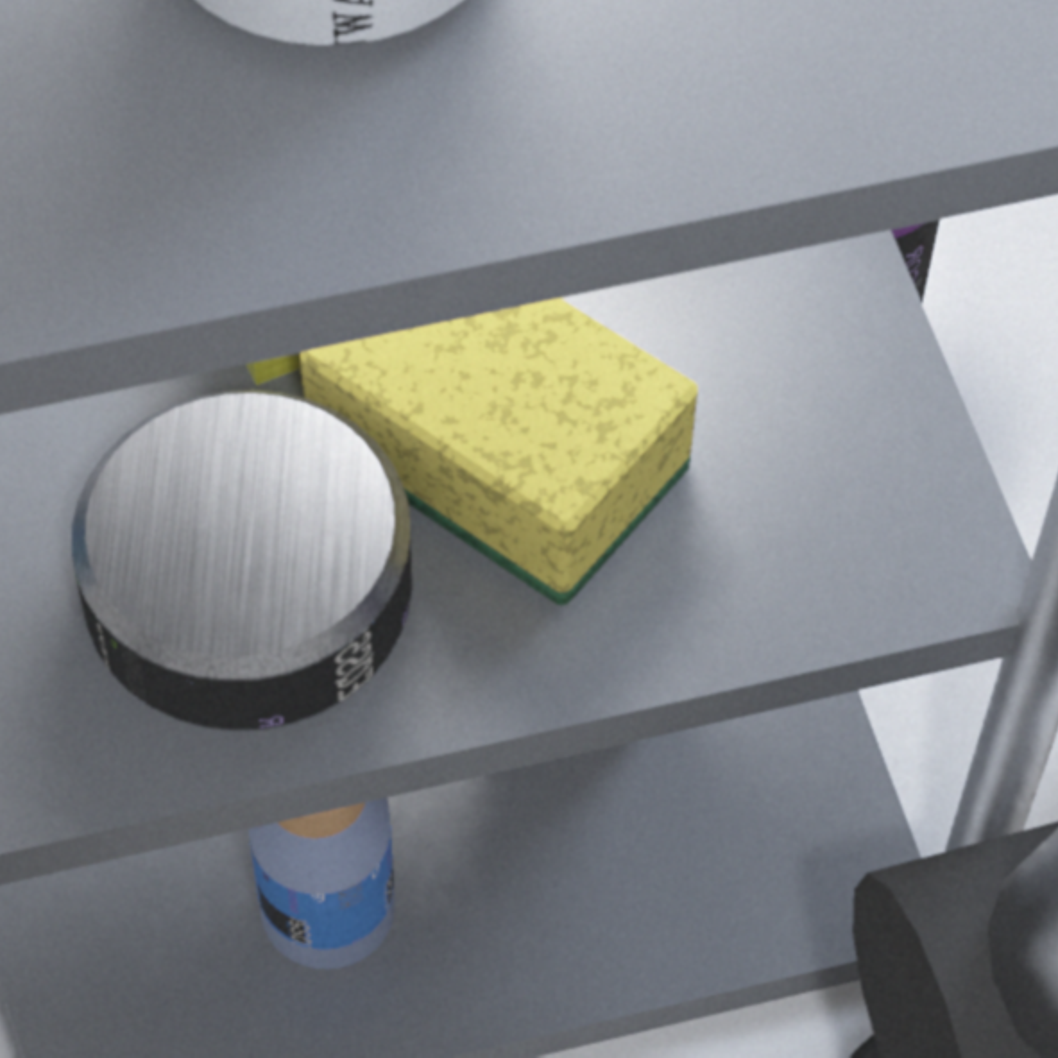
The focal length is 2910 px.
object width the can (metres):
0.083
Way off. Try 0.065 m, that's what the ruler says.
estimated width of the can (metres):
0.065
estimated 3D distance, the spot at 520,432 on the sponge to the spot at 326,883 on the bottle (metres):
0.149
